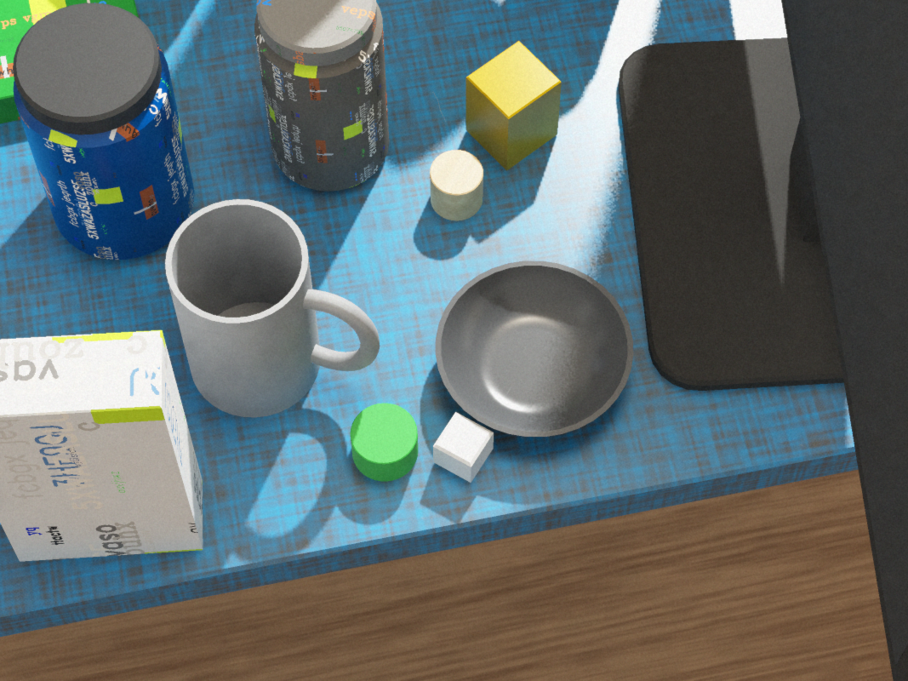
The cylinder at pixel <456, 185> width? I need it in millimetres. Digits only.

28

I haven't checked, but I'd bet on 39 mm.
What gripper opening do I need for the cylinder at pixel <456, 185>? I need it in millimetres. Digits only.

28

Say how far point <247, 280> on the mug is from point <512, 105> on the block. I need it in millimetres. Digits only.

171

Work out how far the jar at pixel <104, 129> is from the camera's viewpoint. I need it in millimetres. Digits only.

1037

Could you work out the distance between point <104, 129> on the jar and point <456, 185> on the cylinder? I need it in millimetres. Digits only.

202

